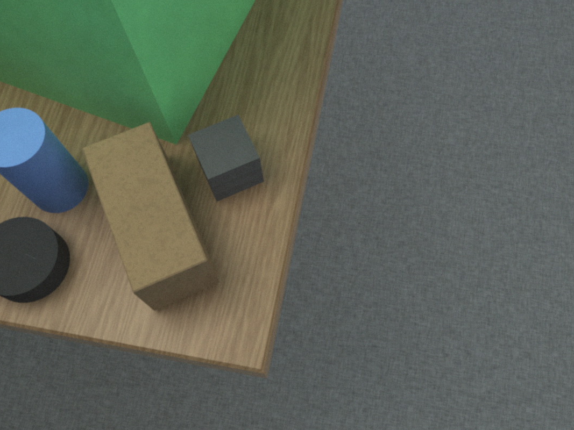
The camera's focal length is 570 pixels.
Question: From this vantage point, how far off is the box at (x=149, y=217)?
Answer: 316 mm, roughly.

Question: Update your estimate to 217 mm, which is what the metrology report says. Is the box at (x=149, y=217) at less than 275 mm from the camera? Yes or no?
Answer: Yes

